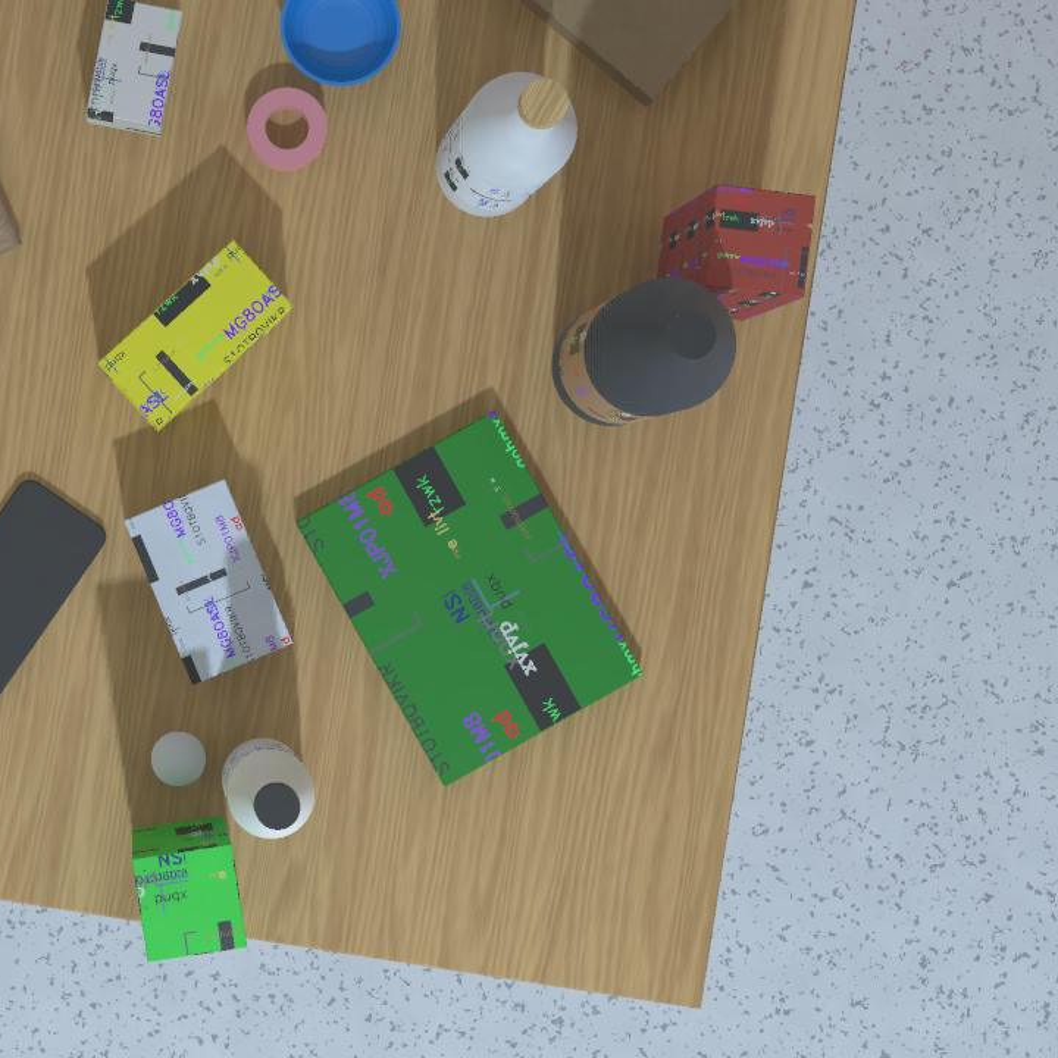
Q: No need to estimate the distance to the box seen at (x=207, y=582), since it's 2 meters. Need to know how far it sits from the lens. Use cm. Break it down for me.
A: Depth ≈ 200.0 cm (from the question)
There's nothing to calculate: the depth is 200.0 cm.
